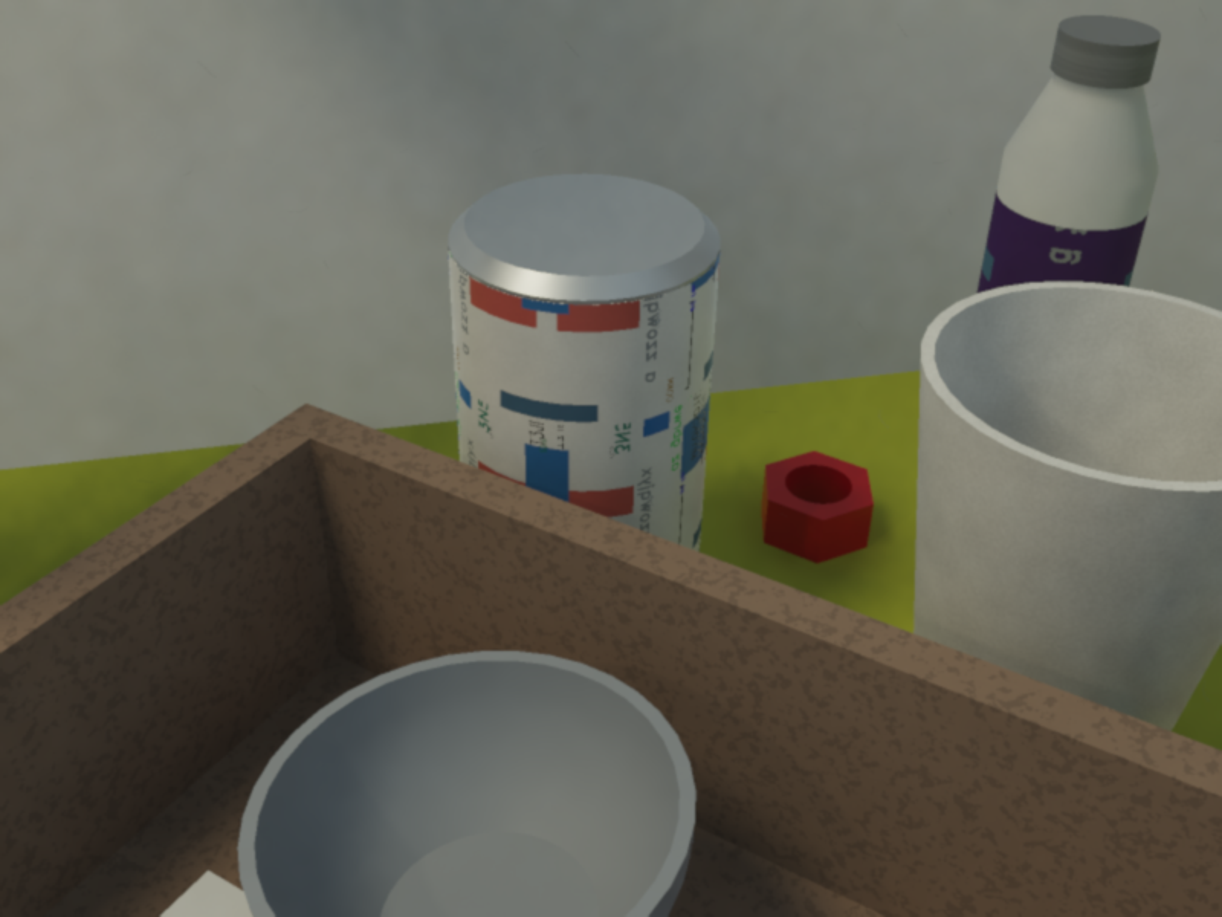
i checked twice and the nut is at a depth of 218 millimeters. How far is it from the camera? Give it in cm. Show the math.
Distance from the camera = 21.8 cm (your figure)
So the depth is 21.8 cm.
